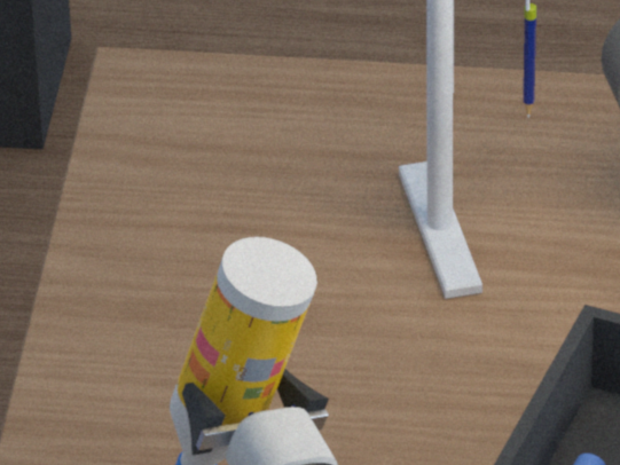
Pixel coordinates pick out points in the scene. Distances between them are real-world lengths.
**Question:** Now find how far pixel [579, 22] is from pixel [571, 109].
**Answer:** 4 ft

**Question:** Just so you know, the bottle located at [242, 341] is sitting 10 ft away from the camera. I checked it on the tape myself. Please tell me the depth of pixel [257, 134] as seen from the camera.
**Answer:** 12 ft

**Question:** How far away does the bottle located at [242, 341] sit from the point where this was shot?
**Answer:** 10 ft

